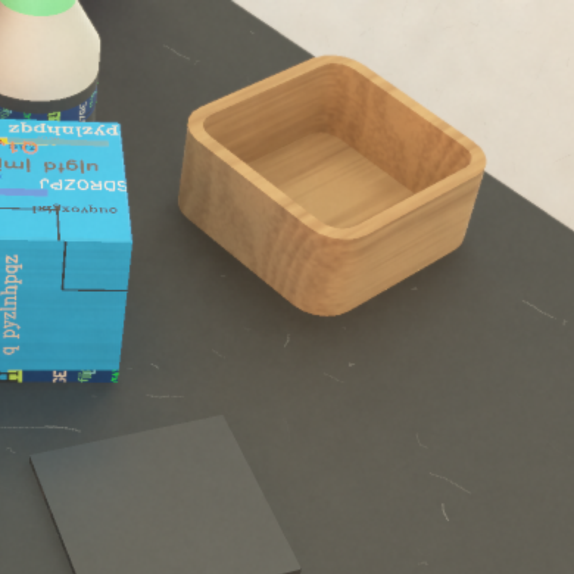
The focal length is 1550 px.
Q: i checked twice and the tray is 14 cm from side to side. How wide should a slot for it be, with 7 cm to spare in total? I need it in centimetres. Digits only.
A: 21
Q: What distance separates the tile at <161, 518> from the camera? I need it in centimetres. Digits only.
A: 68
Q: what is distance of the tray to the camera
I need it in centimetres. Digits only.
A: 87
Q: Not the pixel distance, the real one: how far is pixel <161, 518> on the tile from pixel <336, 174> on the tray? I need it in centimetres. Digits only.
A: 27
